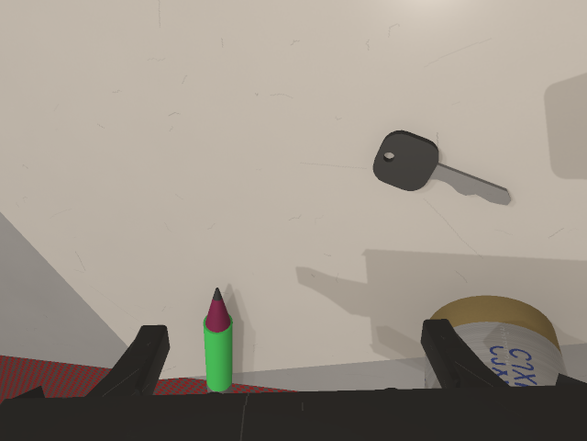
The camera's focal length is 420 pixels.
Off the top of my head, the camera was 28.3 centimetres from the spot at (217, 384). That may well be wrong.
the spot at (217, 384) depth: 25.5 centimetres
